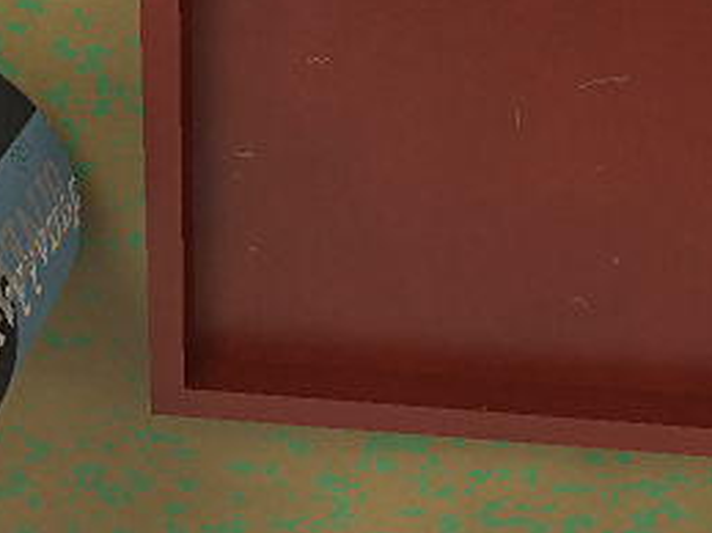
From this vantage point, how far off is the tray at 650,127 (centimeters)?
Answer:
Around 27.1 cm.
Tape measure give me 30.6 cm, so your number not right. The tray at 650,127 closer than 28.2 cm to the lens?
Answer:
No.
